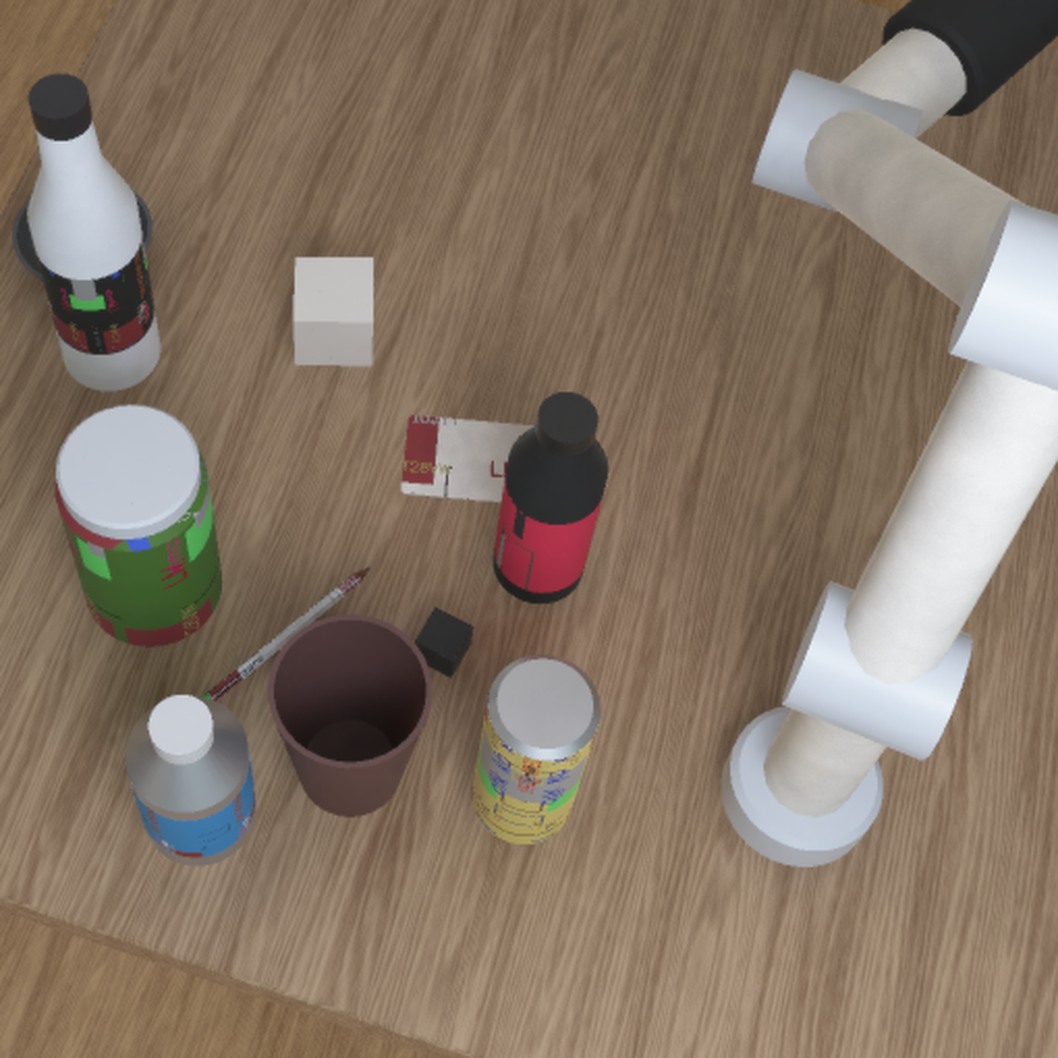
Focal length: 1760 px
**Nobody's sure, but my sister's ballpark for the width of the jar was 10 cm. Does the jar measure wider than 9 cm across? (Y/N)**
N

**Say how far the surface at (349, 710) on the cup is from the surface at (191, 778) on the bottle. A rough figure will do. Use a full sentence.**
The 3D distance between the surface at (349, 710) on the cup and the surface at (191, 778) on the bottle comes to 13 cm.

